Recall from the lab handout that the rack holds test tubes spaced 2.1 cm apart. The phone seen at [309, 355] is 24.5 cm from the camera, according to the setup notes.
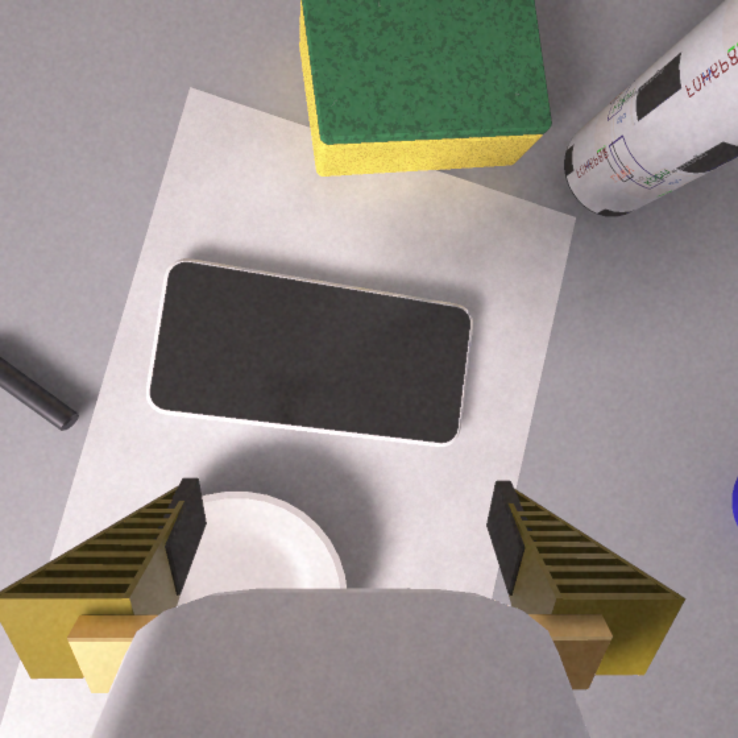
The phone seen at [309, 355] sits 24.5 cm from the camera.
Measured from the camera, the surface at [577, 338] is 28.1 cm away.
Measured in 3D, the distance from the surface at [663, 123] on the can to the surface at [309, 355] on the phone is 19.6 cm.
